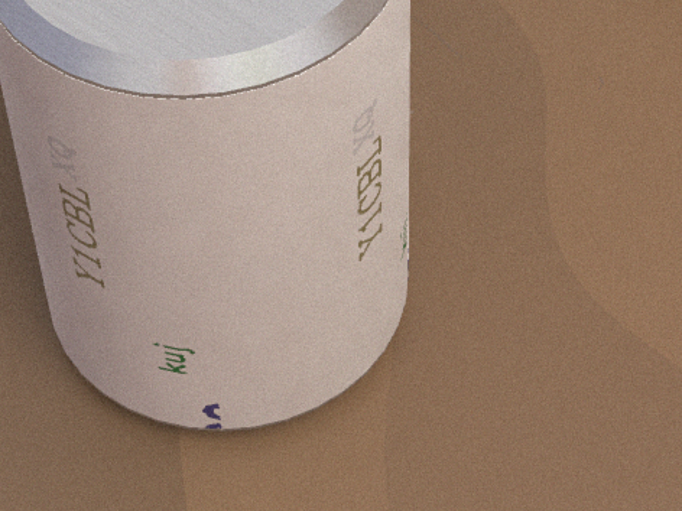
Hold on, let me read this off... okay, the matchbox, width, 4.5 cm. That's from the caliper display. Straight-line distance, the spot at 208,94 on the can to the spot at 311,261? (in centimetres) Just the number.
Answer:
5.5
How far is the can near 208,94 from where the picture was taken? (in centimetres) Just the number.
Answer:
36.6
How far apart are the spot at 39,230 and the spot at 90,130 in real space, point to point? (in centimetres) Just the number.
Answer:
5.1
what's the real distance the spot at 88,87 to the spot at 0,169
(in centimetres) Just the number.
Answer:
12.8
